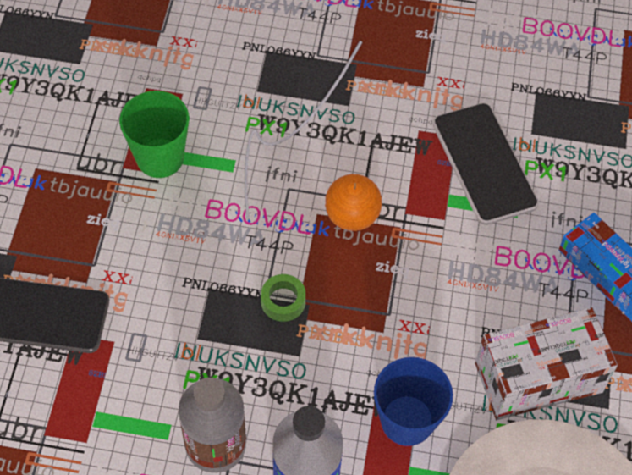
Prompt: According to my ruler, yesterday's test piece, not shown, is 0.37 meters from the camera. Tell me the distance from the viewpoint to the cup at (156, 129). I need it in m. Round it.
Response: roughly 1.6 meters

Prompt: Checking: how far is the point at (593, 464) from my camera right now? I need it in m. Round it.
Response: roughly 1.4 meters

